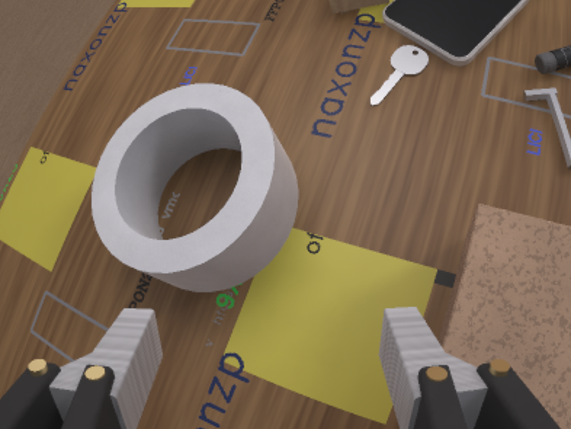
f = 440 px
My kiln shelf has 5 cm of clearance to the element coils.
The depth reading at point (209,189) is 27 cm.
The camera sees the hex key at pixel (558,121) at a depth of 22 cm.
